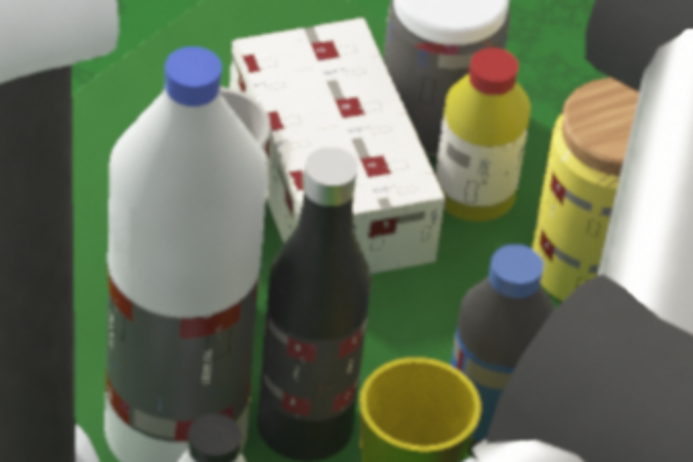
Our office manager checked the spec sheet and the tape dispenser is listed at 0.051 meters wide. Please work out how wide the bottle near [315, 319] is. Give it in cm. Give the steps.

Depth ≈ 174.0 cm
Edge pixels: (268, 298), (366, 309)
Apparent size = √((366 − 268)² + (309 − 298)²) = 99 px
Focal length ≈ 2990 px
True size = depth × apparent size / focal length = 174.0 × 99 / 2990 = 5.8 cm
